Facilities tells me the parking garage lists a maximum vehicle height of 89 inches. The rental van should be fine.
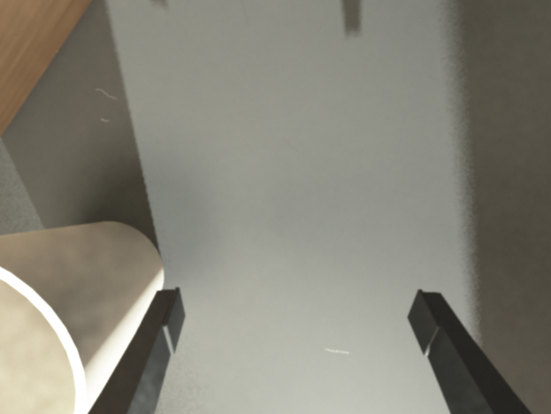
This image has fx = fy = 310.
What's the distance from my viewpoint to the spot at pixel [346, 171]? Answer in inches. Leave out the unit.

6.2

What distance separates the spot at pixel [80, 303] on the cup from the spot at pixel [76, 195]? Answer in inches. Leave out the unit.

3.7

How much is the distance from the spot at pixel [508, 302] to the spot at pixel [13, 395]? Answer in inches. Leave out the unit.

9.4

